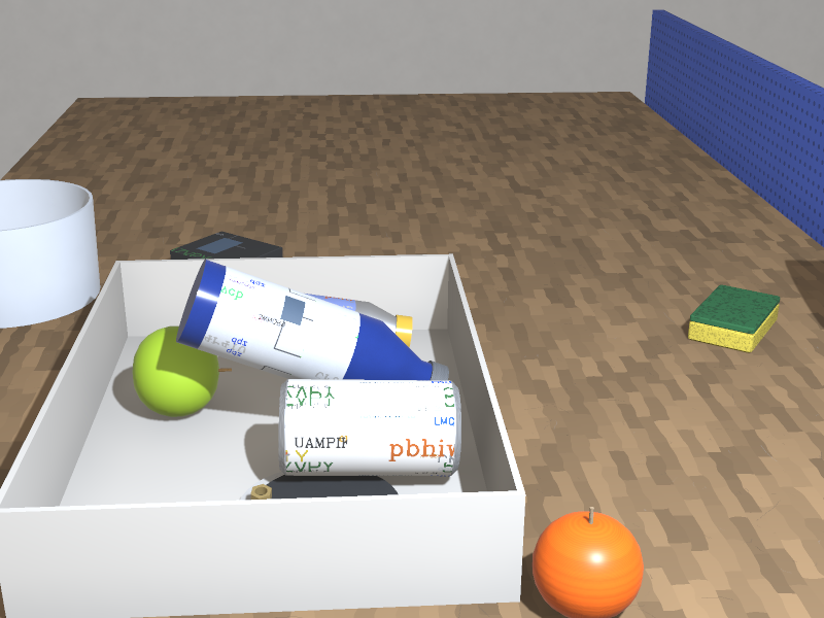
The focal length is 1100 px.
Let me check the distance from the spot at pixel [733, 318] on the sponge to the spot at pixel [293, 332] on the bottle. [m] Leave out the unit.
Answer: 0.433
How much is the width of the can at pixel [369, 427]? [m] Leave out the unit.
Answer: 0.064
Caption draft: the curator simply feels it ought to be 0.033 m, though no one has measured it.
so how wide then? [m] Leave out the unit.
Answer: 0.064
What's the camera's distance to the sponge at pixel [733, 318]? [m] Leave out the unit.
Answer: 0.991
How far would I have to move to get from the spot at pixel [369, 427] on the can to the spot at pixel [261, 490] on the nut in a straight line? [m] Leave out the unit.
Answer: 0.085
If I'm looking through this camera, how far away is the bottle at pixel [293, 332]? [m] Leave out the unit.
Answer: 0.77
